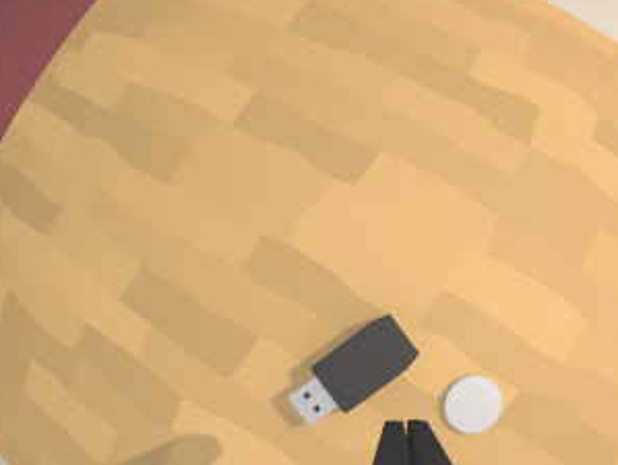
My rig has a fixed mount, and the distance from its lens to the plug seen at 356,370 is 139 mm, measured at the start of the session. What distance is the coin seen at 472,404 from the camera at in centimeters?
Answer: 13.6
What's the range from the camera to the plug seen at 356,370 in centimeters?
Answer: 13.9
